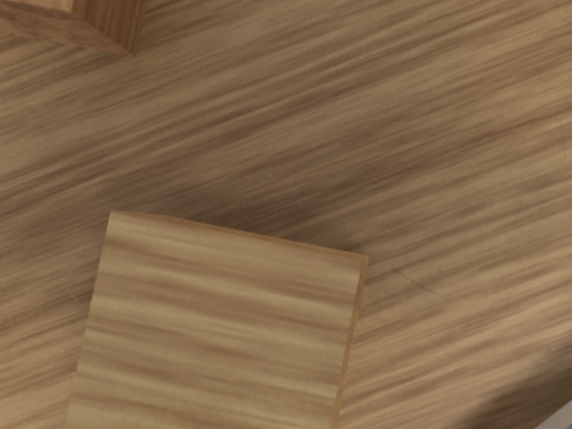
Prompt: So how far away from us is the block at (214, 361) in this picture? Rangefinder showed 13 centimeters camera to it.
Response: The camera sees the block at (214, 361) at a depth of 13 centimeters.

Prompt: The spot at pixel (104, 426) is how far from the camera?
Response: The distance from the camera to the spot at pixel (104, 426) is 13.2 centimeters.

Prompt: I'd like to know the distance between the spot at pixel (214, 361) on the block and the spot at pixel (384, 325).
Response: The vector from the spot at pixel (214, 361) on the block to the spot at pixel (384, 325) has a length of 3.9 centimeters.

